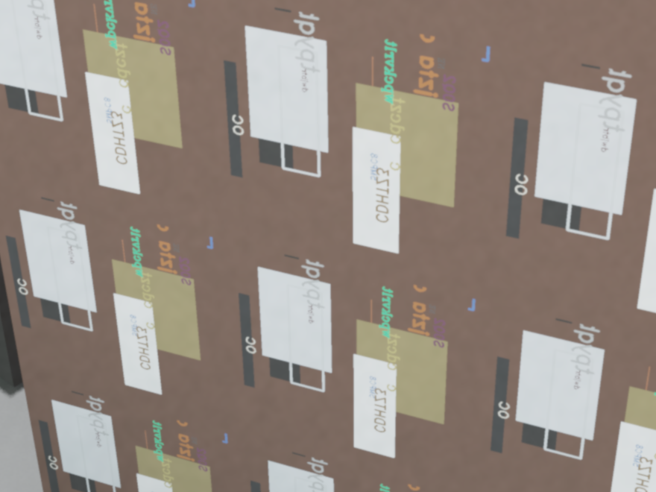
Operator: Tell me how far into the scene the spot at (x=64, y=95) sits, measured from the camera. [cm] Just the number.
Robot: 30.3
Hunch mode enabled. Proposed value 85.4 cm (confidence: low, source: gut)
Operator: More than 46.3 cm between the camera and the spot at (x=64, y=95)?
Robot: no
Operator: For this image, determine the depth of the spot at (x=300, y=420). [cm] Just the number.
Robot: 33.3
